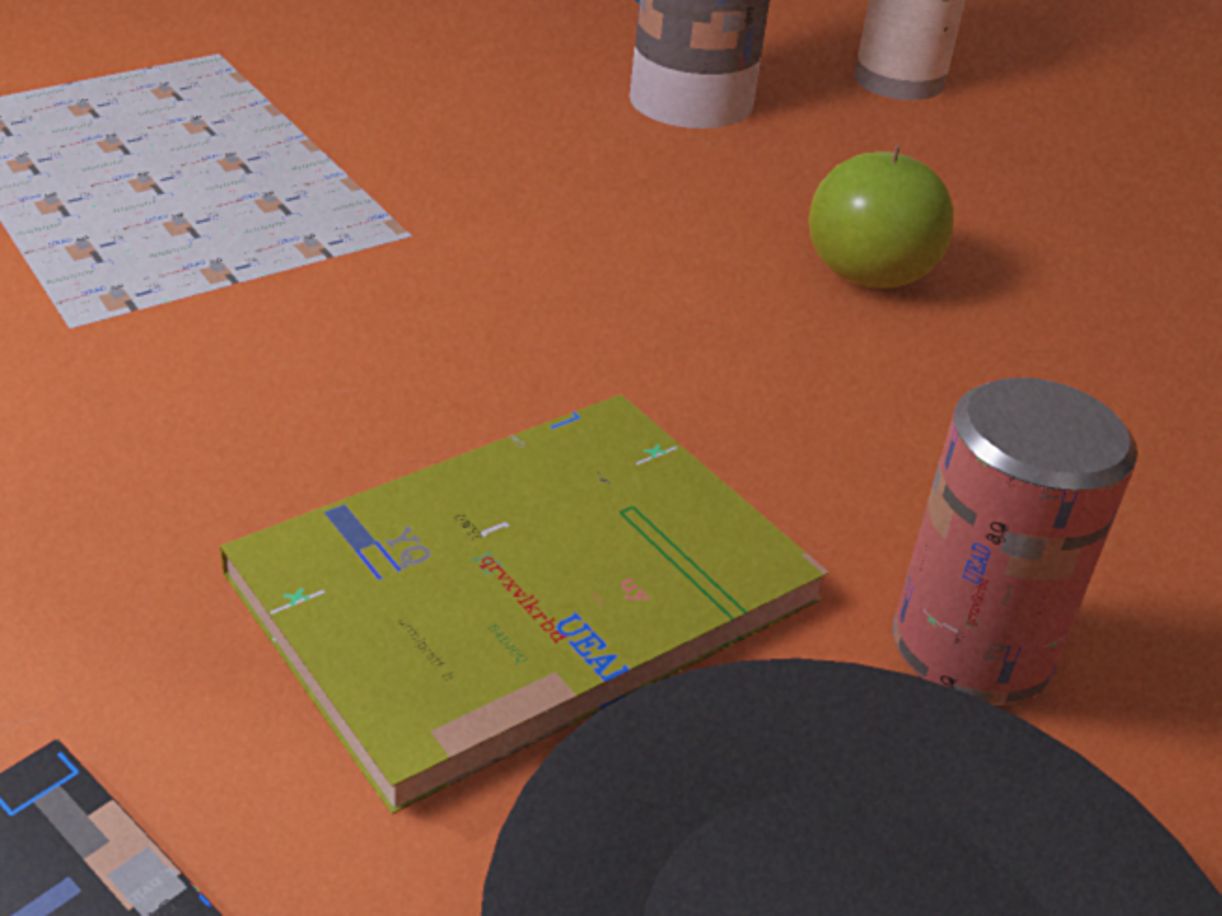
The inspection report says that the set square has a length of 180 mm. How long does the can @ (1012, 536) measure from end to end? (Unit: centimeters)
12.9 centimeters.
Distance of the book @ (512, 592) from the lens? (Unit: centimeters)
60.6 centimeters.
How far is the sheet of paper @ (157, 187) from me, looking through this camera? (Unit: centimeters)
90.9 centimeters.
